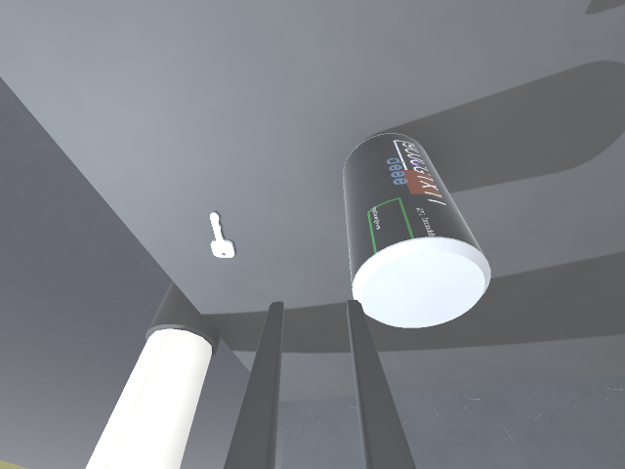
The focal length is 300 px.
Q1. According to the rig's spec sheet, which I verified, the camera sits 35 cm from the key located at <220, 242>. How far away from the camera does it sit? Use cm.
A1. 35 cm.

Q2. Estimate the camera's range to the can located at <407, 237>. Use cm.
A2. About 15.9 cm.

